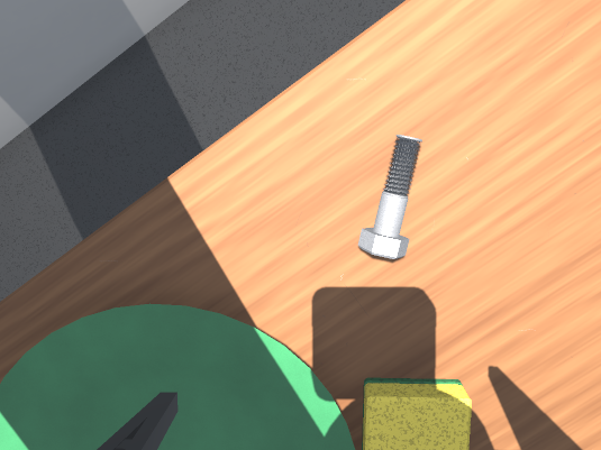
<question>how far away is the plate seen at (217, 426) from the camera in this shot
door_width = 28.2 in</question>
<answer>Around 12.6 in</answer>
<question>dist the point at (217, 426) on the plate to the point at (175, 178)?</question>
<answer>Around 6.4 in</answer>
